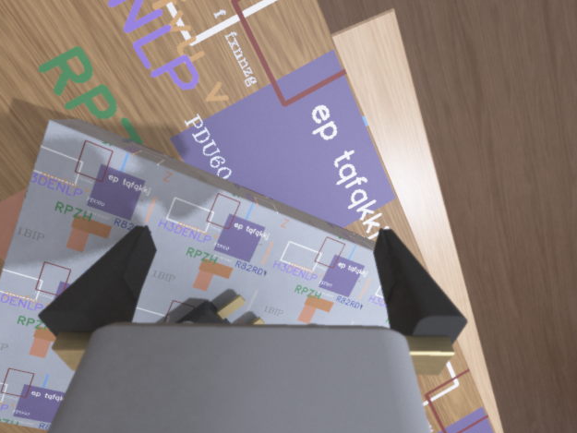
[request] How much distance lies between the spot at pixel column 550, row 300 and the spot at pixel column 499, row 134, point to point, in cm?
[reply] About 67 cm
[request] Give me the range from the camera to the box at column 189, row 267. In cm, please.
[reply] About 22.1 cm
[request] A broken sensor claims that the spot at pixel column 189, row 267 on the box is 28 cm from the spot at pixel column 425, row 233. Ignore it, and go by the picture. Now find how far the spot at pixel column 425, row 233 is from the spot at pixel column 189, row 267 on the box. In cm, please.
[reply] About 19.9 cm
